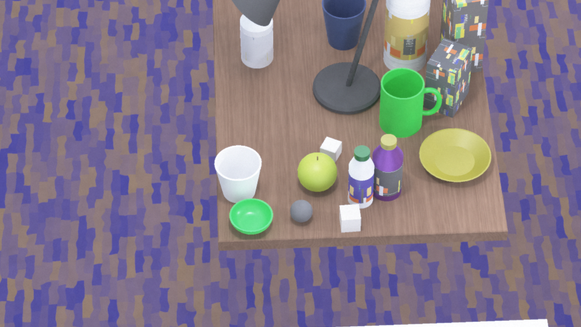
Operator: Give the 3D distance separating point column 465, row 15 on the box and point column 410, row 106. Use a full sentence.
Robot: A straight line from point column 465, row 15 on the box to point column 410, row 106 would be 0.22 m long.
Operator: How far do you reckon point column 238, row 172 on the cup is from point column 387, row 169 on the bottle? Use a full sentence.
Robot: The vector from point column 238, row 172 on the cup to point column 387, row 169 on the bottle has a length of 0.3 m.
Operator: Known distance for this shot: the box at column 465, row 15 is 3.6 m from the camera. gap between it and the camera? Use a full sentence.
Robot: Along the camera's viewing axis, the box at column 465, row 15 is 3.6 m out.
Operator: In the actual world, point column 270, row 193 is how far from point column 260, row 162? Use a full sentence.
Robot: Going straight from point column 270, row 193 to point column 260, row 162 covers 0.08 m.
